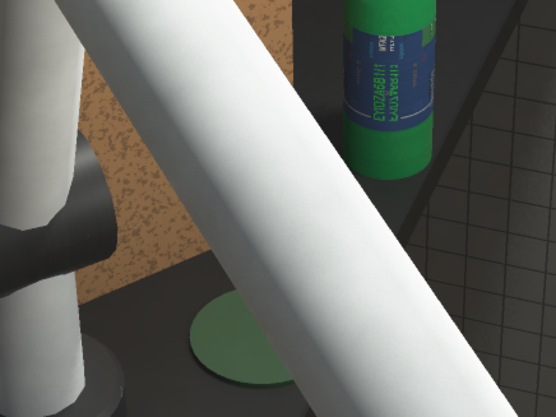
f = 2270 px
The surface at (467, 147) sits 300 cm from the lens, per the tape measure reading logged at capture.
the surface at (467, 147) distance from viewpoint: 300 cm.
